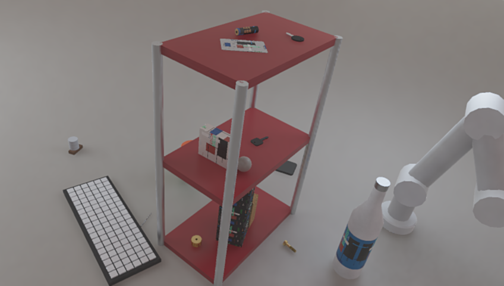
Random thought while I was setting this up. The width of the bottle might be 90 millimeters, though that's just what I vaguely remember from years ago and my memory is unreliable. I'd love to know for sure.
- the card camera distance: 722 millimeters
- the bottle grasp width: 72 millimeters
